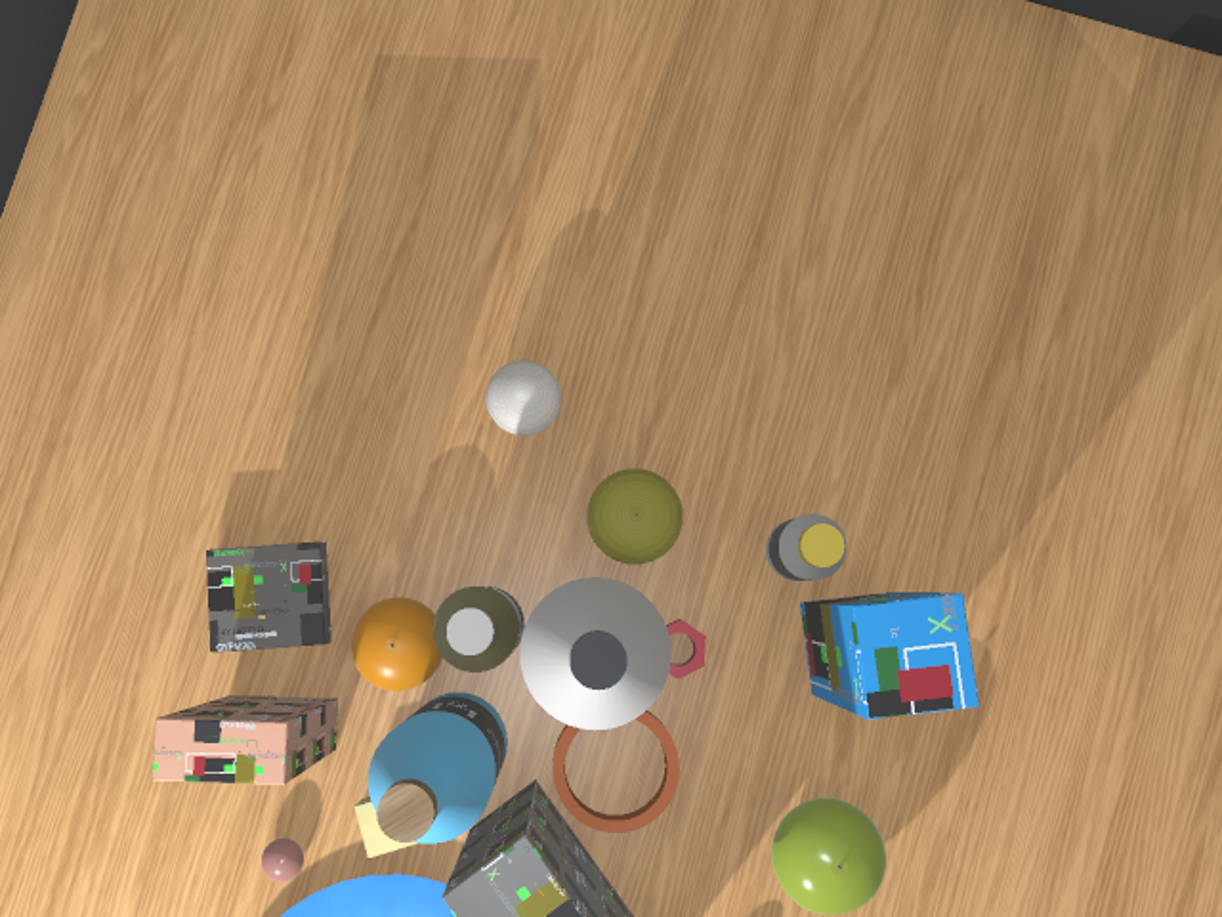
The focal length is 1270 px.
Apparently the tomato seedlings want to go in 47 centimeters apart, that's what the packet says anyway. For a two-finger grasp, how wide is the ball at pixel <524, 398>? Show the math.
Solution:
Distance from the camera ~ 93.6 cm
Edge pixels: (487, 398), (560, 398)
Size in the image = 560 - 487 = 73 px
Physical size = distance from the camera * size in the image / focal length = 93.6 * 73 / 1270 = 5.4 cm
